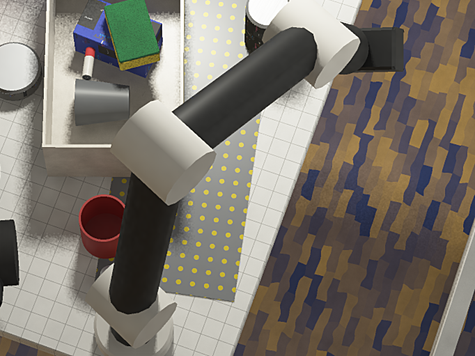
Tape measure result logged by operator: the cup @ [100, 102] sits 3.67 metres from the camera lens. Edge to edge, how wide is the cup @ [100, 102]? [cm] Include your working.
Depth = 367.0 cm (your figure)
Edge pixels: (74, 102), (129, 102)
Apparent span = 129 − 74 = 55 px
Focal length ≈ 2150 px
True span = depth × apparent span ÷ focal length = 367.0 × 55 ÷ 2150 = 9.4 cm
